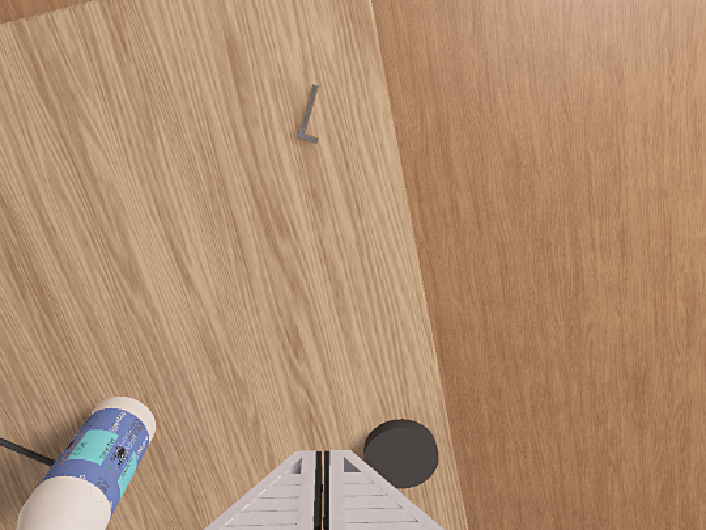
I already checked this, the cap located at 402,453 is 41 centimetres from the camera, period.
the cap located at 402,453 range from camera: 41 centimetres
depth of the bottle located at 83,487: 31.8 centimetres
